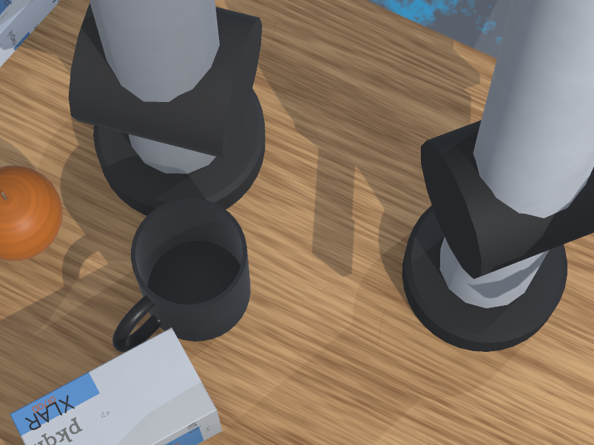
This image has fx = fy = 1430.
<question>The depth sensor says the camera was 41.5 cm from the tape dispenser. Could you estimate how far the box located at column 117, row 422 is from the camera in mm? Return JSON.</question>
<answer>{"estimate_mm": 918}</answer>
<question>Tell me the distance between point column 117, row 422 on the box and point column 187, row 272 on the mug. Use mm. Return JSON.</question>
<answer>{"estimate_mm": 147}</answer>
